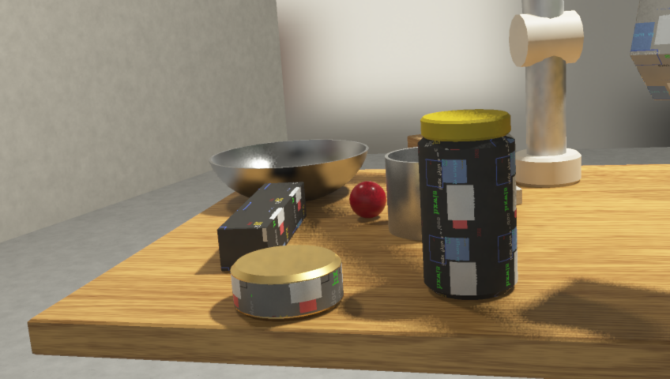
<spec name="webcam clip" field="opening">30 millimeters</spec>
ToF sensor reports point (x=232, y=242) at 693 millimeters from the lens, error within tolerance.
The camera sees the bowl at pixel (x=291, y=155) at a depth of 1061 millimeters.
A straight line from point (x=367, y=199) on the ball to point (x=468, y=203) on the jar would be 264 millimeters long.
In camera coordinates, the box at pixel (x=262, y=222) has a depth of 704 millimeters.
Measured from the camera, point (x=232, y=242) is 693 millimeters away.
